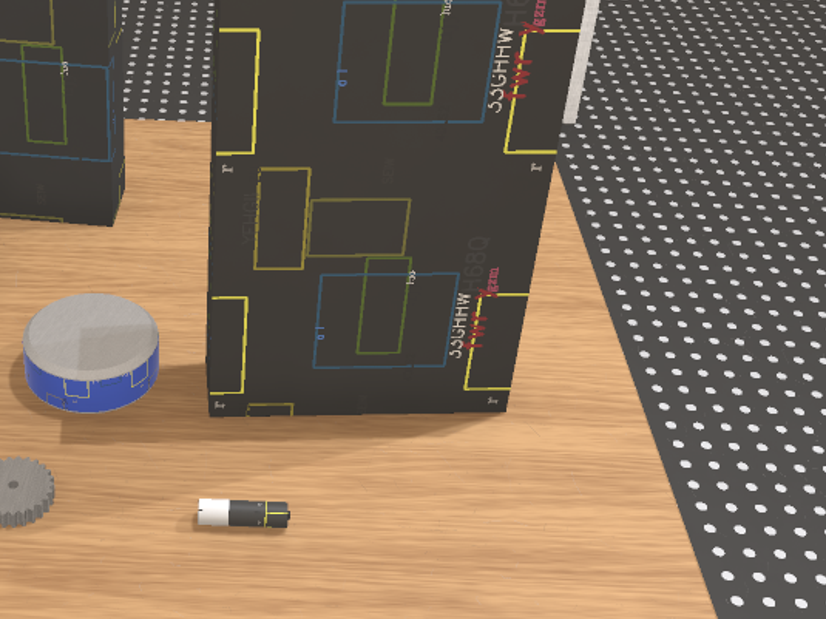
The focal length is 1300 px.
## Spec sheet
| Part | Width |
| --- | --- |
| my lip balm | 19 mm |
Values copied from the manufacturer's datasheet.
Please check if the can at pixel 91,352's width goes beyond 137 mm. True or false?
false
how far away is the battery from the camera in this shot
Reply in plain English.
The z-distance from the camera to the battery is 720 mm.
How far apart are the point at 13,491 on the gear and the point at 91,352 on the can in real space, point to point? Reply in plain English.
Going straight from the point at 13,491 on the gear to the point at 91,352 on the can covers 103 mm.
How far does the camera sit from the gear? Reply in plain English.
In camera coordinates, the gear has a depth of 732 mm.
